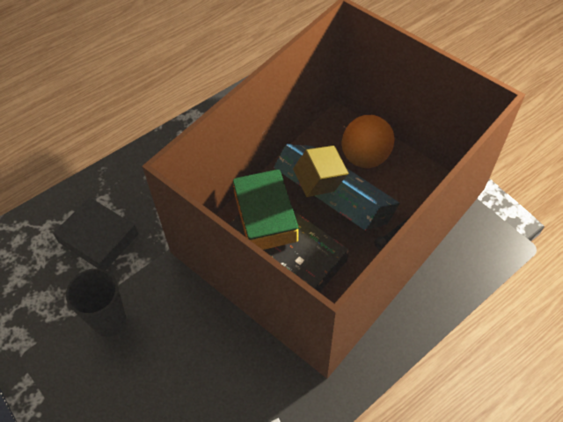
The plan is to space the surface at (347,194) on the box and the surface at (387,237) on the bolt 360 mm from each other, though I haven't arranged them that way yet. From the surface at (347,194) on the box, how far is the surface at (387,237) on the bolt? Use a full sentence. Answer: The Euclidean distance from the surface at (347,194) on the box to the surface at (387,237) on the bolt measures 100 mm.
